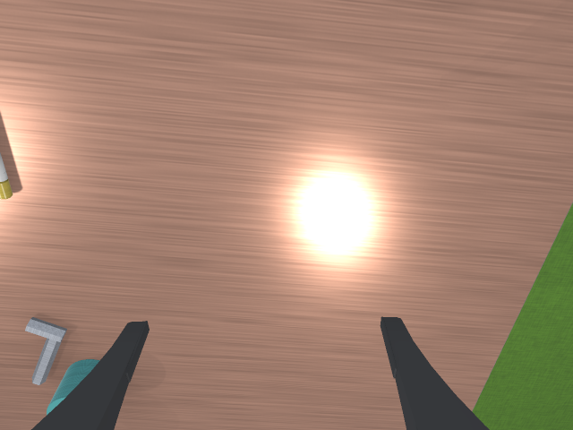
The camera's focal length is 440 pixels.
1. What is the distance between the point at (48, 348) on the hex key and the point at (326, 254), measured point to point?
Approx. 192 millimeters.
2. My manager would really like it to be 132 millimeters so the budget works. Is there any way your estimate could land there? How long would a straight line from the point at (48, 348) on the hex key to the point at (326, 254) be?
Approx. 192 millimeters.
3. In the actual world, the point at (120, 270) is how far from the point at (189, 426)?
Approx. 155 millimeters.
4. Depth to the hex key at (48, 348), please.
Approx. 289 millimeters.
